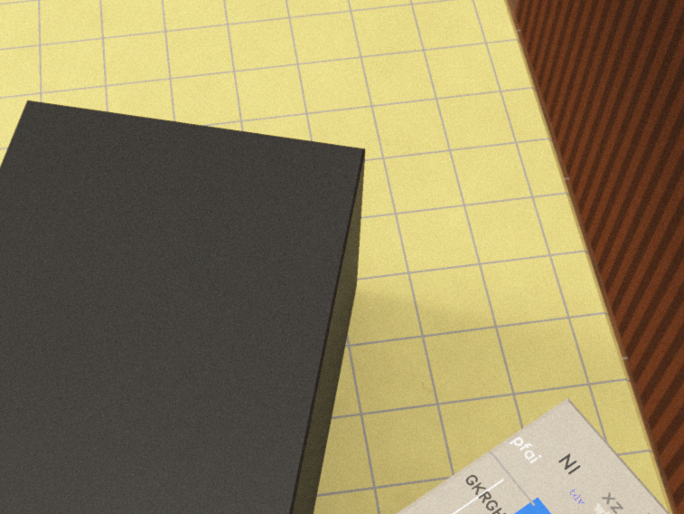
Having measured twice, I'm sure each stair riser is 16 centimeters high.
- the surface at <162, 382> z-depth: 30.5 centimeters
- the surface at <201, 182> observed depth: 34.2 centimeters
